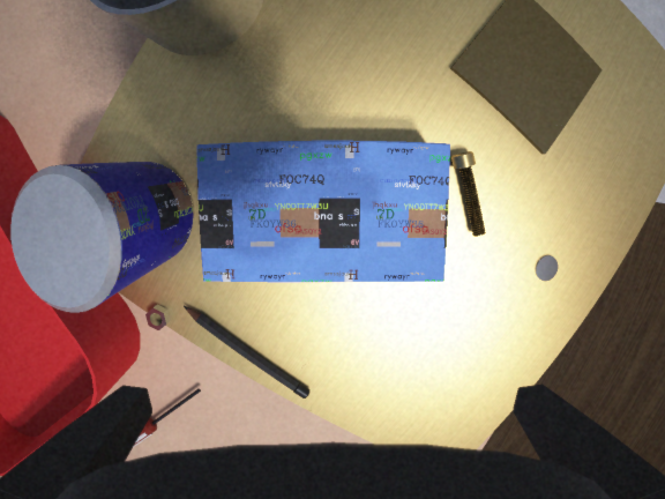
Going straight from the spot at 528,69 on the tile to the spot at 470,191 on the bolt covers 10.1 centimetres.
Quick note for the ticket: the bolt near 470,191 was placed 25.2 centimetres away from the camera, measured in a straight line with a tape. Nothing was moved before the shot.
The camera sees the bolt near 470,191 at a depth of 25.2 centimetres.
